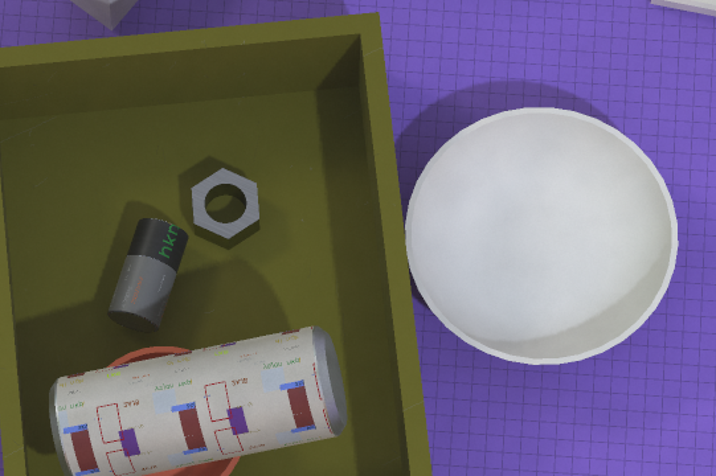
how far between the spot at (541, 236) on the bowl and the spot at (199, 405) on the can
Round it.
Measured in 3D, the distance from the spot at (541, 236) on the bowl to the spot at (199, 405) on the can is 0.2 metres.
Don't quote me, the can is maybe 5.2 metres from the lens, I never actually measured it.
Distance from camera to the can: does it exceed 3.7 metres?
no
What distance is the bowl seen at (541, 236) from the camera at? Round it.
In camera coordinates, the bowl seen at (541, 236) has a depth of 2.8 metres.
